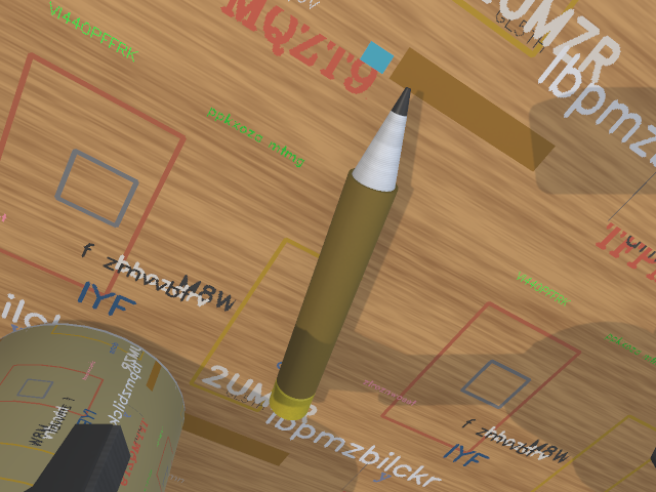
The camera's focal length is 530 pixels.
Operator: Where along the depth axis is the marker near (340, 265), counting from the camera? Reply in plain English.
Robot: The camera sees the marker near (340, 265) at a depth of 154 mm.
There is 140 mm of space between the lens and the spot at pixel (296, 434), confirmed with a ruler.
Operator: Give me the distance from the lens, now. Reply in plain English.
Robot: The camera is separated from the spot at pixel (296, 434) by 140 mm.
